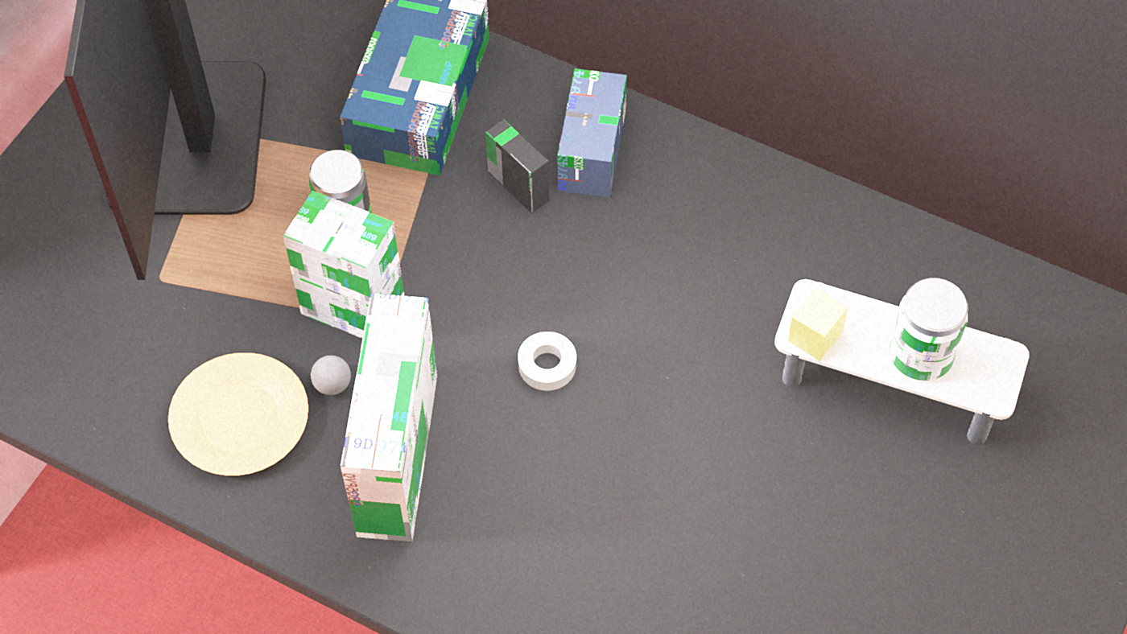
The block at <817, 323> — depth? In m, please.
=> 1.98
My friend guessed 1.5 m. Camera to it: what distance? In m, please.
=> 1.98
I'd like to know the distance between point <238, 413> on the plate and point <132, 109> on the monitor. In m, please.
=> 0.35
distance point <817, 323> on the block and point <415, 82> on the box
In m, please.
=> 0.56
